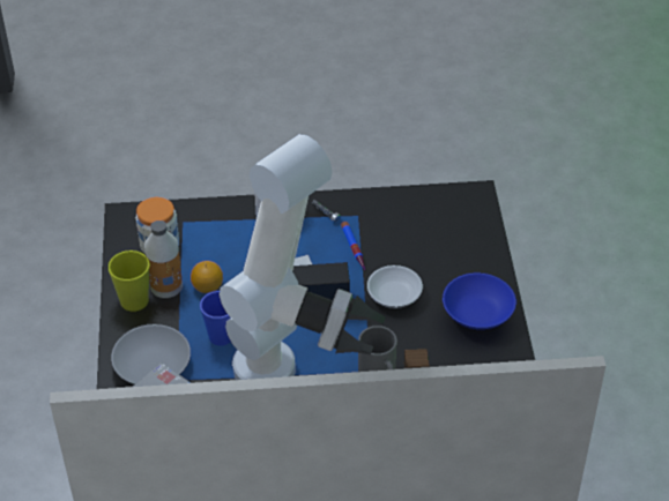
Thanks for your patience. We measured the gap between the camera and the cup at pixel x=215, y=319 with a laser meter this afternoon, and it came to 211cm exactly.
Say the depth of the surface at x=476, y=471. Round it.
~188cm.

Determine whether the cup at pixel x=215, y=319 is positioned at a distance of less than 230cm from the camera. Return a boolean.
True

